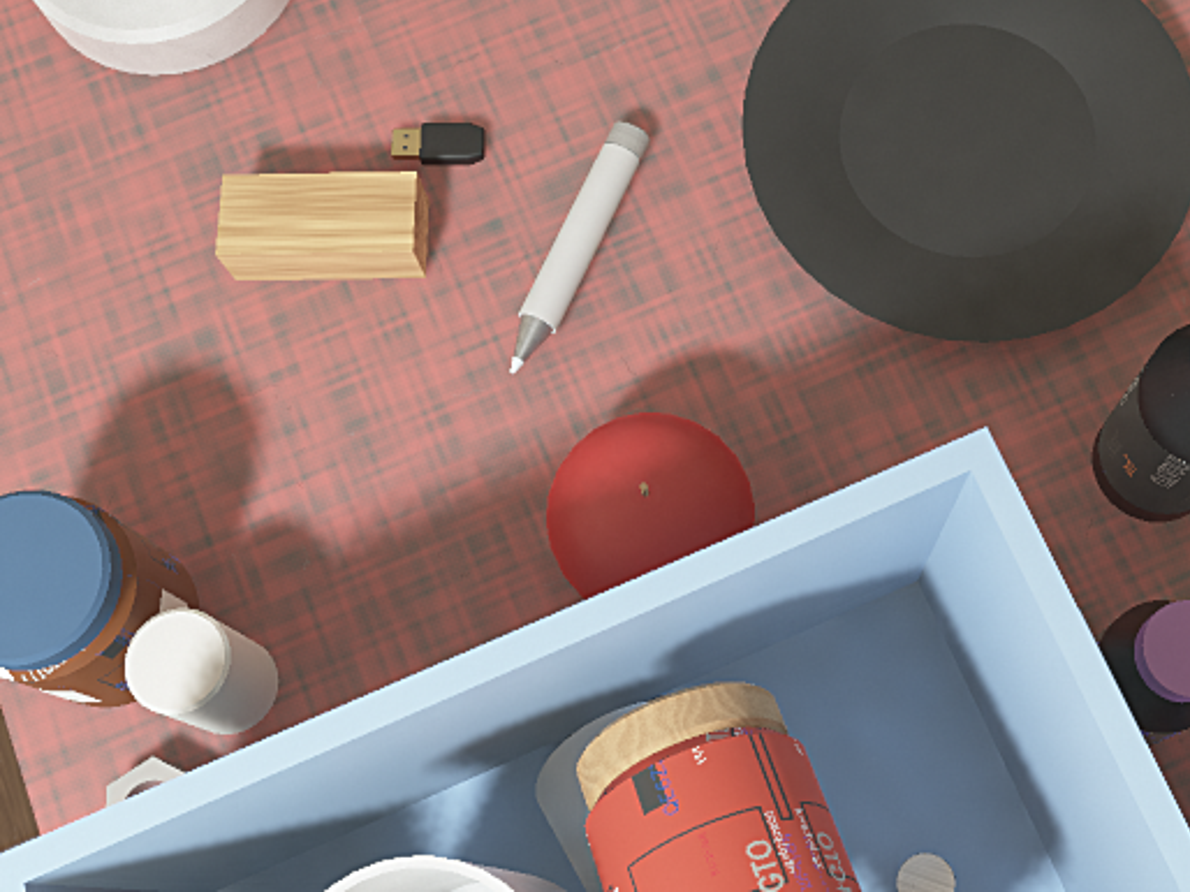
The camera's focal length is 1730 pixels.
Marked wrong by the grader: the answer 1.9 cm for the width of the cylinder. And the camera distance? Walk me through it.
True size ≈ 3.4 cm
Opposite edges: (178, 719), (225, 626)
Apparent size = √((225 − 178)² + (719 − 626)²) = 104 px
Depth = focal length × true size ÷ apparent size = 1730 × 3.4 ÷ 104 = 56.6 cm
